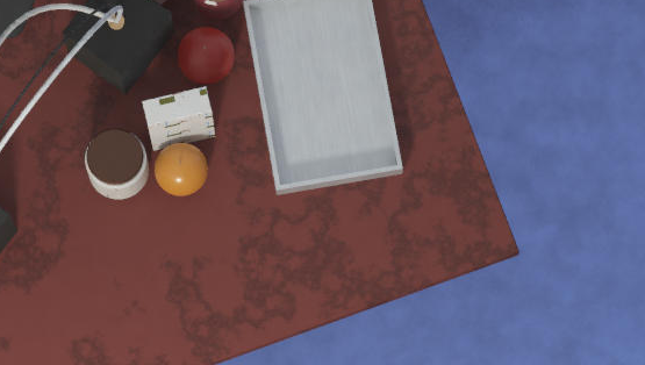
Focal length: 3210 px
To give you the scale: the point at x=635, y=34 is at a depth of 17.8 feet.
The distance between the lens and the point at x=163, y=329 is 15.2 feet.
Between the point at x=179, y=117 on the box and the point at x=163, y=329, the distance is 1.1 feet.
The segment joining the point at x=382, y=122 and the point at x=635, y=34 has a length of 2.9 feet.
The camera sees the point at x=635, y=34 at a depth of 17.8 feet.
